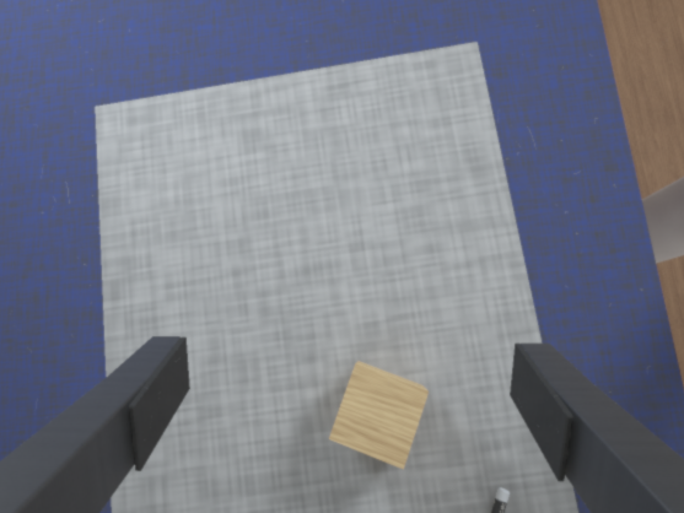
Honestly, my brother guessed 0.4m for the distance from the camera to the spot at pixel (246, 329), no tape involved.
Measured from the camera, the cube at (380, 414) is 0.383m away.
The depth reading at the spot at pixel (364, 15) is 0.507m.
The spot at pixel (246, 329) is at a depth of 0.461m.
